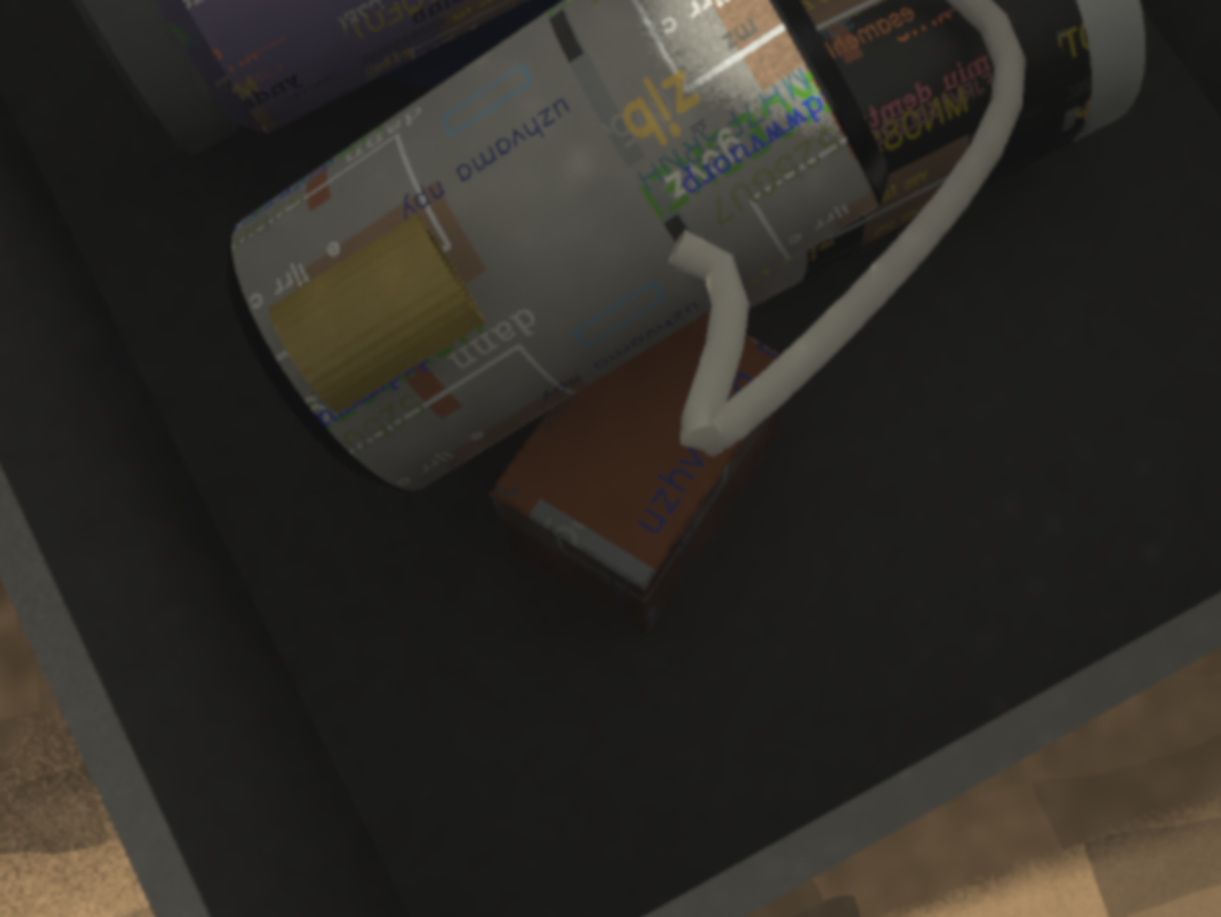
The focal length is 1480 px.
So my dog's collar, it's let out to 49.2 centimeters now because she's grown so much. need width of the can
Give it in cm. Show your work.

Depth: about 29.1 cm
Endpoints: (461, 70), (637, 354)
Size in the image = sqrt((637 - 461)^2 + (354 - 70)^2) = 334 px
Physical size = depth * size in the image / focal length = 29.1 * 334 / 1480 = 6.6 cm
